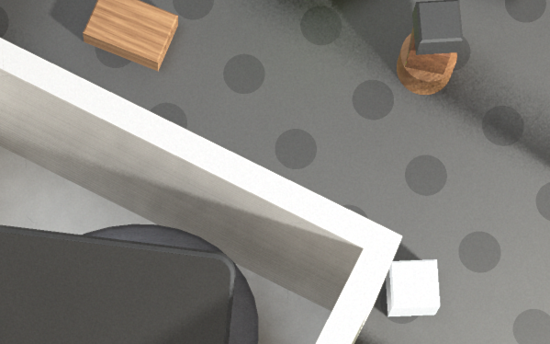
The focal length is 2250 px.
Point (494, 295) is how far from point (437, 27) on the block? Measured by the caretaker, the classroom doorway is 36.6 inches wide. ~6.3 inches
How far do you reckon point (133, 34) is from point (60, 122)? ~5.4 inches
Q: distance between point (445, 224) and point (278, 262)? ~4.6 inches
